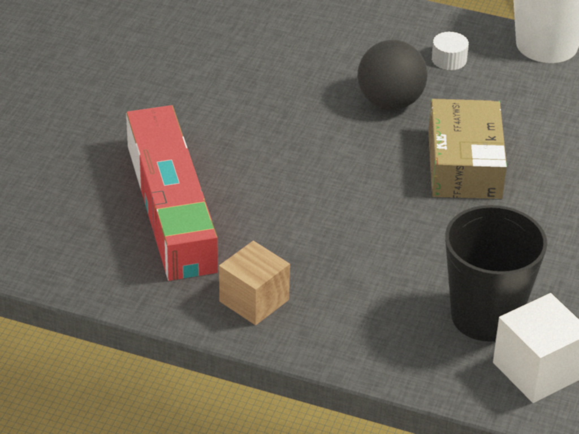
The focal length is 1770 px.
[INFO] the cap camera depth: 5.7 ft
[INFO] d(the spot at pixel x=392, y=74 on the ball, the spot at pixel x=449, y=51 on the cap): 0.4 ft
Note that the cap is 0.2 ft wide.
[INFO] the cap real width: 0.2 ft
